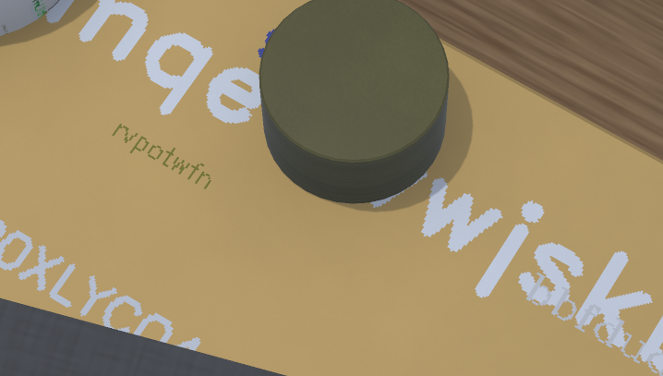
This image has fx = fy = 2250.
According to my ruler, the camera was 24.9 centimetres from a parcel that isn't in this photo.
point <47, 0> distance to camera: 71.8 centimetres.
